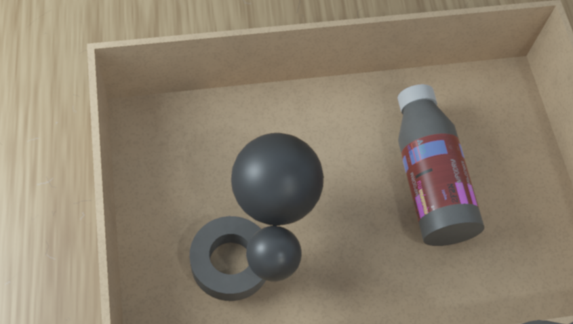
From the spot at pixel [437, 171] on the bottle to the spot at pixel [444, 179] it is 0.9 centimetres.
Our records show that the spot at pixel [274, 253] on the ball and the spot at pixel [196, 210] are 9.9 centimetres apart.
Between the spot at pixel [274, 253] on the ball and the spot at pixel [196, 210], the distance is 9.9 centimetres.
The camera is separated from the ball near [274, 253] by 53.2 centimetres.
